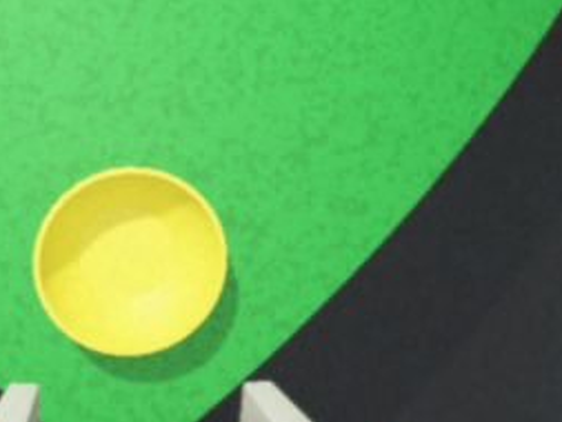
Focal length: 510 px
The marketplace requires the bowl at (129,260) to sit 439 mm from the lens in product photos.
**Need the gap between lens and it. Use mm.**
363 mm

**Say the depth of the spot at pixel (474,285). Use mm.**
1801 mm

